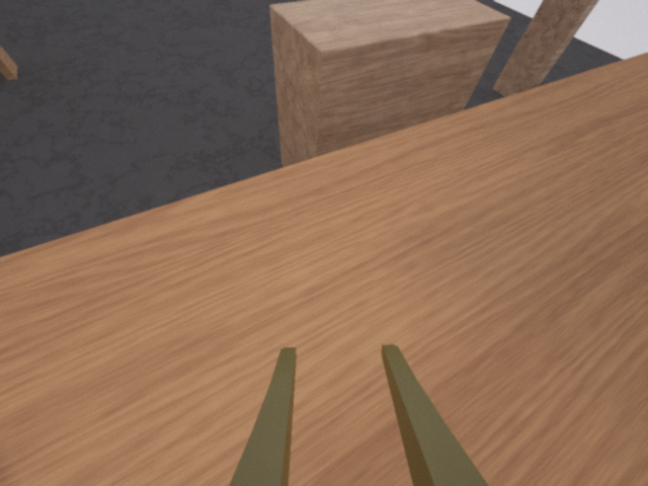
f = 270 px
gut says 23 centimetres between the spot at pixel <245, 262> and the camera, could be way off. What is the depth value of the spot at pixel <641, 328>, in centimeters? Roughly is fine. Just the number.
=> 20
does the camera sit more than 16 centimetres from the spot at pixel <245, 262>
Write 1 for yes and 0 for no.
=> 1
